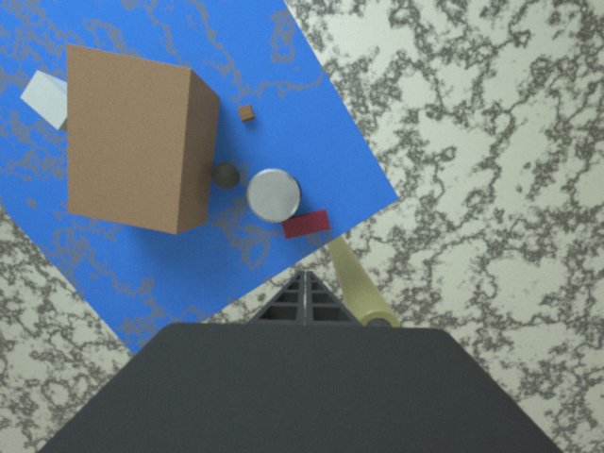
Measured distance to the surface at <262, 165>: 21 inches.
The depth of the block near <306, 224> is 21 inches.
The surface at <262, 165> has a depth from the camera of 21 inches.
